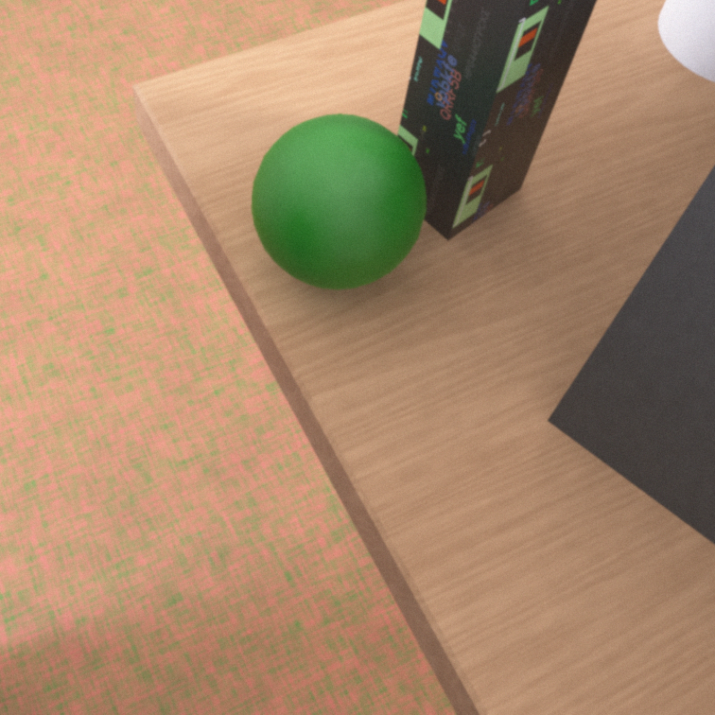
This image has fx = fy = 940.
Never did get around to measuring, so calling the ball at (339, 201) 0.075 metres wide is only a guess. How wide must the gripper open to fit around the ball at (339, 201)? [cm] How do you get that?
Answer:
Distance from the camera ~ 35.6 cm
Endpoints: (277, 263), (400, 140)
Apparent size = sqrt((400 - 277)**2 + (263 - 140)**2) = 174 px
True size = distance from the camera * apparent size / focal length = 35.6 * 174 / 940 = 6.6 cm
